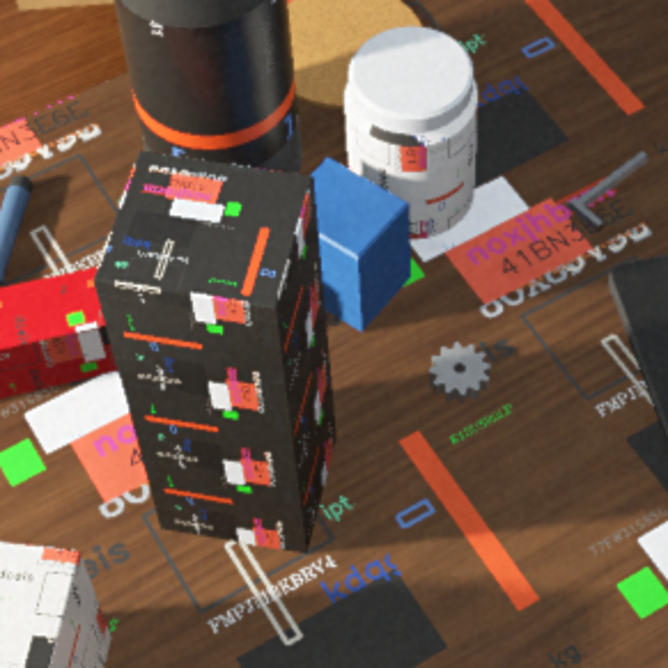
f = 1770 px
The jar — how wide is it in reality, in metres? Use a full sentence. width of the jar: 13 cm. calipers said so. The true width of the jar is 0.13 meters.
